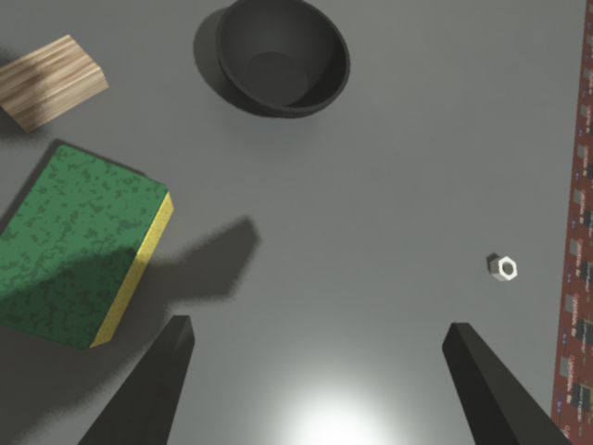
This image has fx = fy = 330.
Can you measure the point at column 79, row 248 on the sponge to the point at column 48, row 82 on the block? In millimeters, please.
~107 millimeters
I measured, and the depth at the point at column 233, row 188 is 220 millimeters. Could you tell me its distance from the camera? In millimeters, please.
220 millimeters
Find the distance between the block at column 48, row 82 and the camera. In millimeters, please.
~188 millimeters
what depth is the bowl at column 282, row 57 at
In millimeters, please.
~251 millimeters
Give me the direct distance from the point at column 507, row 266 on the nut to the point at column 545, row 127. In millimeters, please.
~153 millimeters
